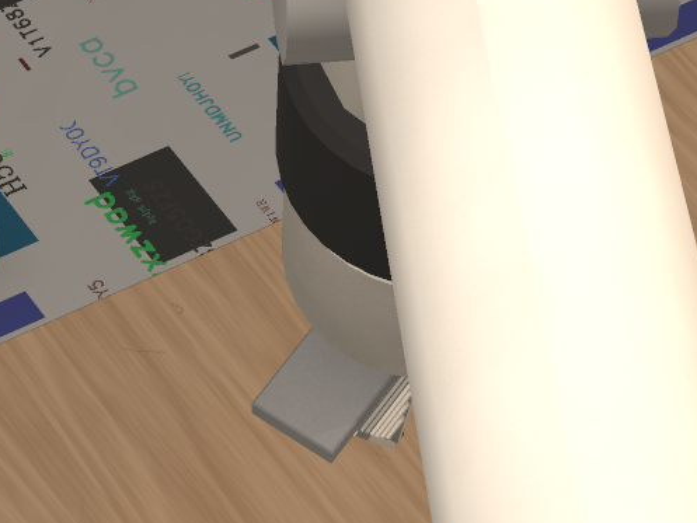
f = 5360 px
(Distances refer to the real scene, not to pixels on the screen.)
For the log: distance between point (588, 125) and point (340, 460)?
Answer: ~796 mm
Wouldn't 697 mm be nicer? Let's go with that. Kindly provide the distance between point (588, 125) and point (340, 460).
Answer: ~796 mm
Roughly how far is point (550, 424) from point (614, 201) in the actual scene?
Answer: ~69 mm
